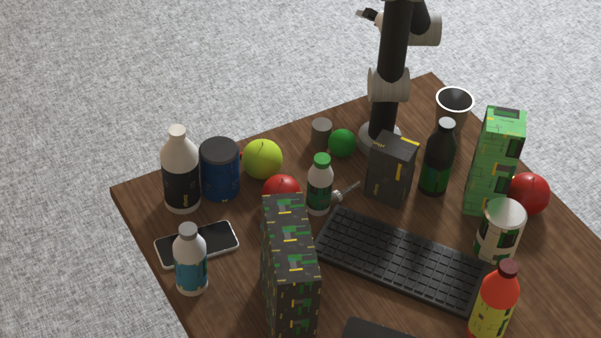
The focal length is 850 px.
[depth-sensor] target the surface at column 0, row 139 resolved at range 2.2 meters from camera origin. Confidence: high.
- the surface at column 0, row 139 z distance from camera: 2.2 meters
